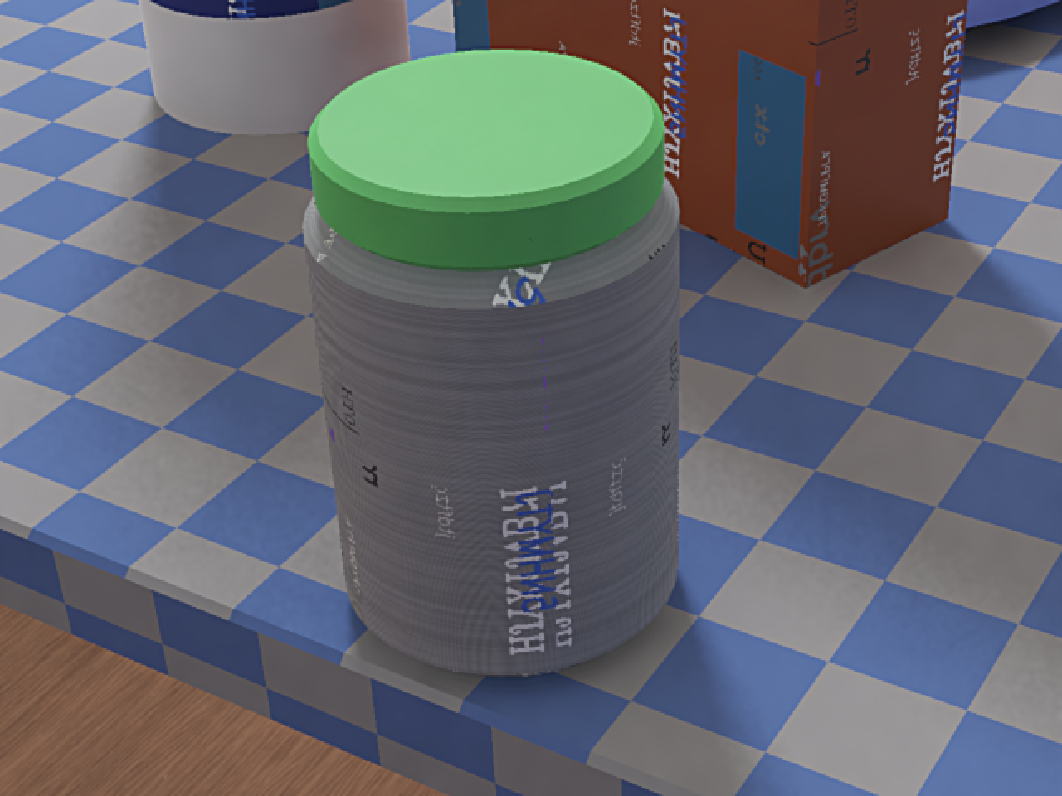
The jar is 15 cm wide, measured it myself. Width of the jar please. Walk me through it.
Actual span = 15.0 cm, as given
Answer: 15.0 cm
